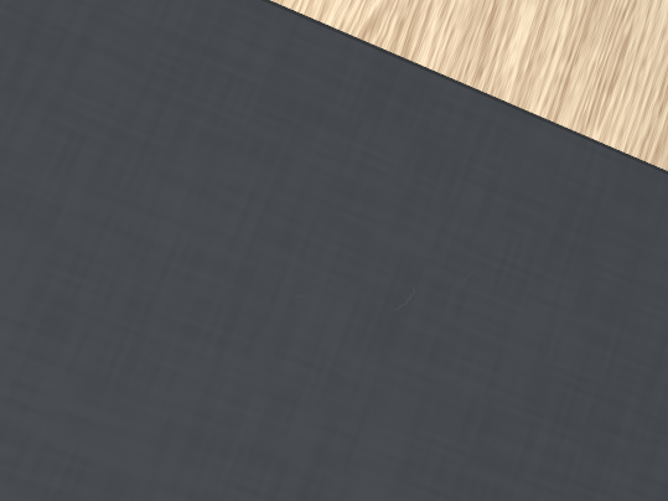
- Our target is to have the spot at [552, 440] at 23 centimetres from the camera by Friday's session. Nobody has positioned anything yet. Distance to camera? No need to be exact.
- 21 centimetres
